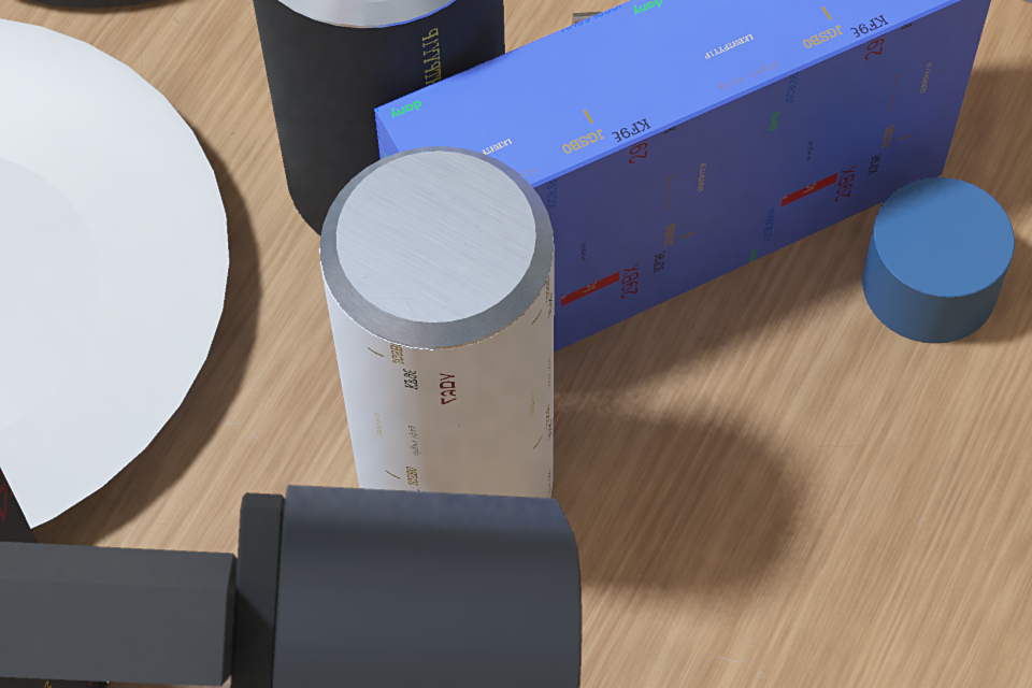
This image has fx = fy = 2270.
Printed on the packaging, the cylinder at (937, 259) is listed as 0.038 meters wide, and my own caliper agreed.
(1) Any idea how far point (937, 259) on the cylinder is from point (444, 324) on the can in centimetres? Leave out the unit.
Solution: 18.7
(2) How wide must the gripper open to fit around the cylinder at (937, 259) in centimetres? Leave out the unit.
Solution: 3.8
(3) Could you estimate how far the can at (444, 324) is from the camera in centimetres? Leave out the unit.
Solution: 50.1
